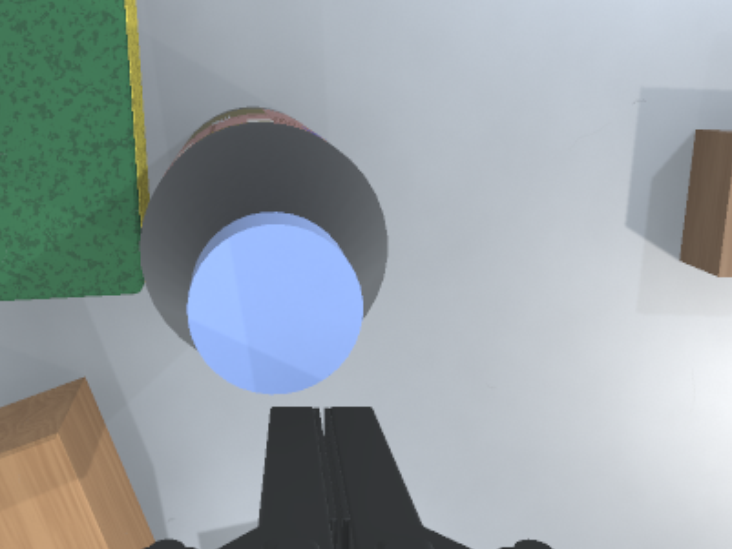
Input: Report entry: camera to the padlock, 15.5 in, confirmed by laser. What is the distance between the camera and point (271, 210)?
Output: 6.3 in
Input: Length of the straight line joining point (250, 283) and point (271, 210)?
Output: 0.9 in
